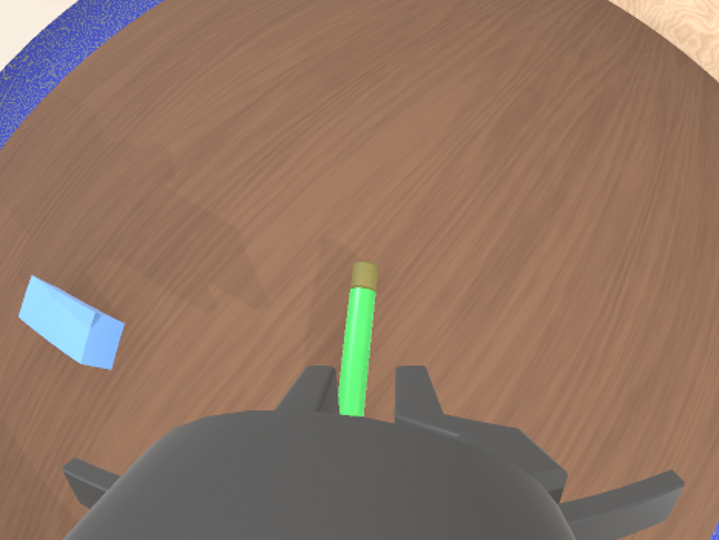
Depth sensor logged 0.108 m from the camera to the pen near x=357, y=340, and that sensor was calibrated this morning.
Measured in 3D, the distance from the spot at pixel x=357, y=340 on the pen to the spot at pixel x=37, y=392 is 0.163 m.
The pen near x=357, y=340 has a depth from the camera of 0.108 m.
